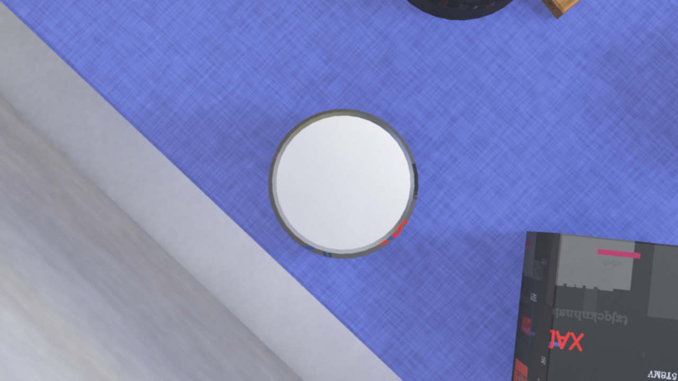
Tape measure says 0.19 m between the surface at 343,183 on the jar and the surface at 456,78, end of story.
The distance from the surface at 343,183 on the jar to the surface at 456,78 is 0.19 m.
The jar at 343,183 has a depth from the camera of 0.9 m.
